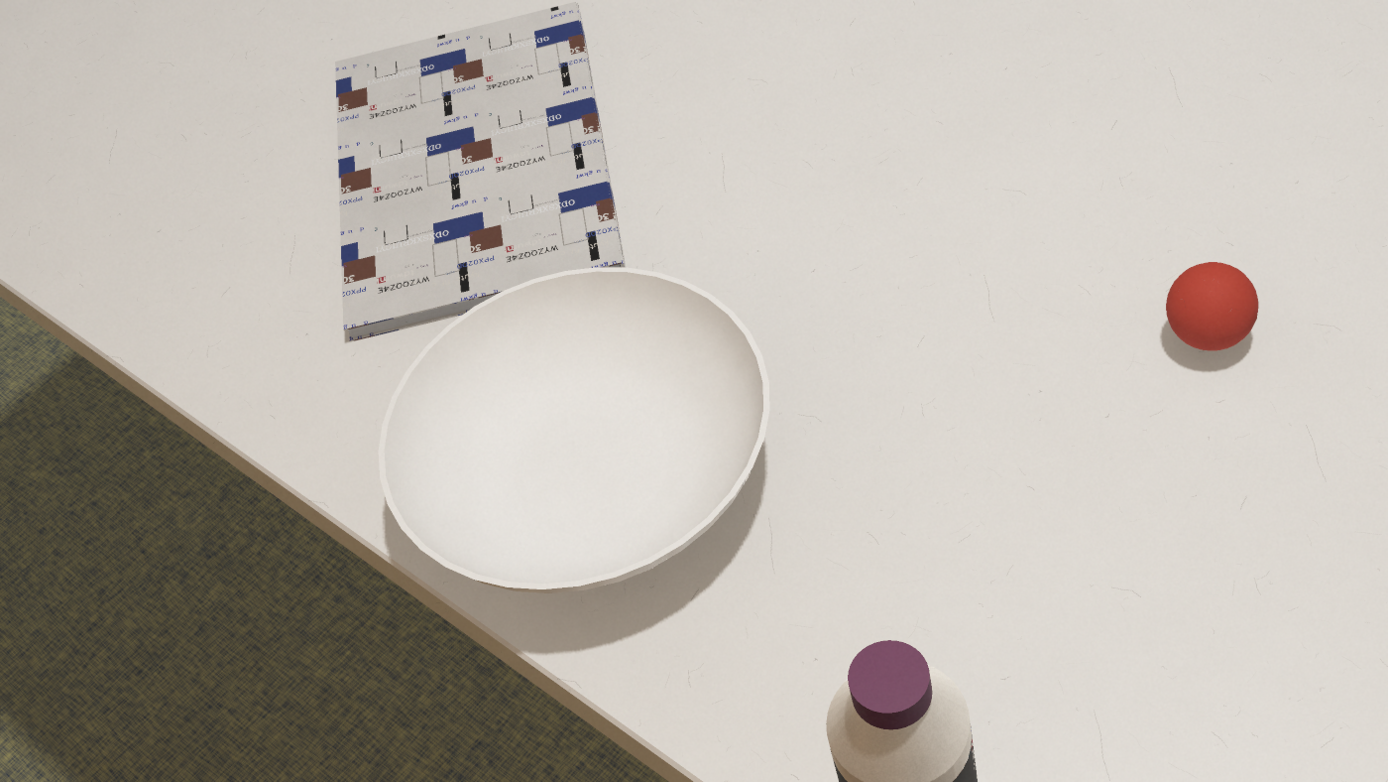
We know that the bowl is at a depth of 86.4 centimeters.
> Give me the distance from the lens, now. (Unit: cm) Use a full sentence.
The distance from the camera to the bowl is 86.4 centimeters.
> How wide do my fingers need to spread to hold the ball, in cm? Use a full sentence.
For the ball, the width is 4.1 centimeters.
